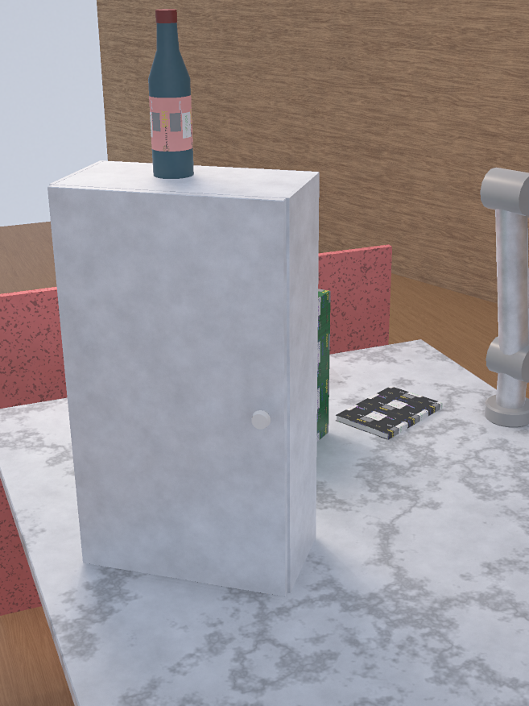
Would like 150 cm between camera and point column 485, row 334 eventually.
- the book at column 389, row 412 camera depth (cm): 218
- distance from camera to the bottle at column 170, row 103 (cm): 144
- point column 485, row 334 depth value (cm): 449
